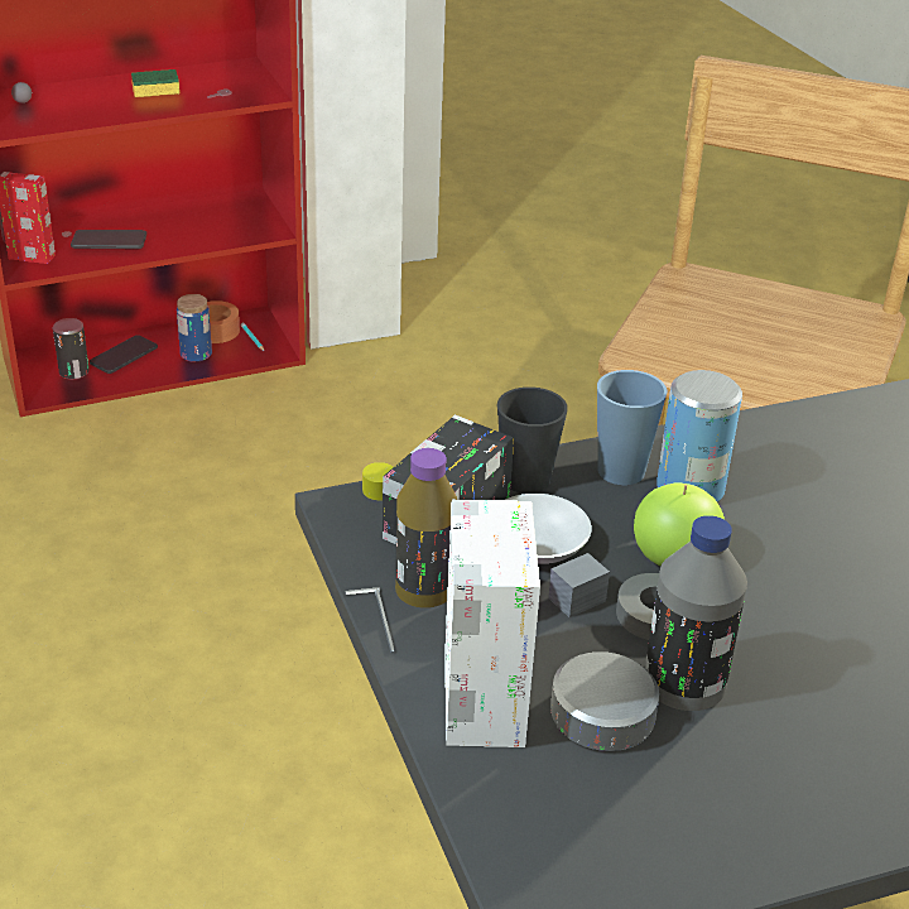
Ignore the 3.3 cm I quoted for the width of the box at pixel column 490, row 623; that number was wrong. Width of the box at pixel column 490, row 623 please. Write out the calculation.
Distance from the camera: about 109.7 cm
Opposite edges: (447, 621), (535, 625)
Size in pixels = sqrt((535 - 447)^2 + (625 - 621)^2) = 88 px
Focal length: about 1470 px
True size = distance from the camera * size in pixels / focal length = 109.7 * 88 / 1470 = 6.6 cm
